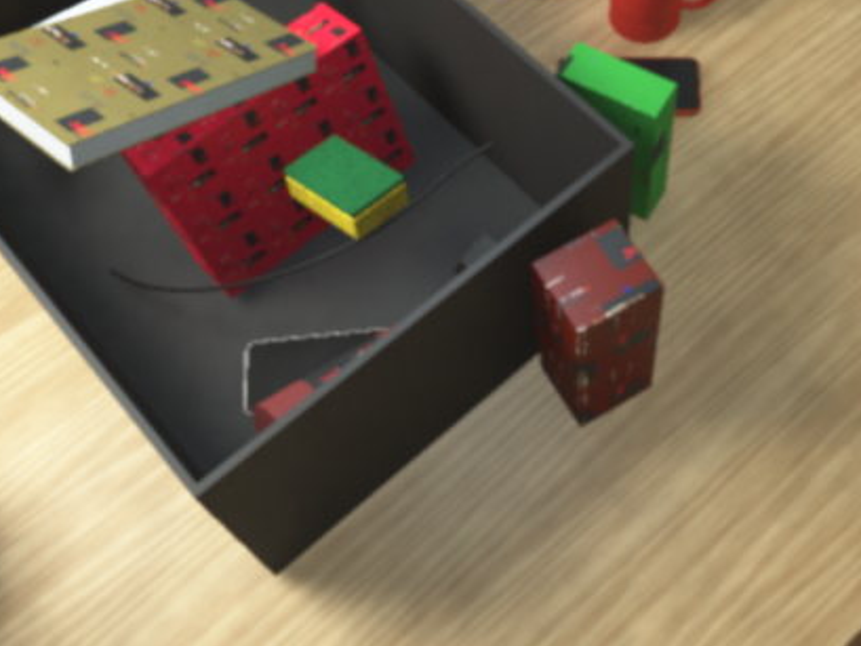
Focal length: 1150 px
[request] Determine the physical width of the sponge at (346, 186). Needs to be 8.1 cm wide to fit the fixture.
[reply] 6.2 cm, roughly.
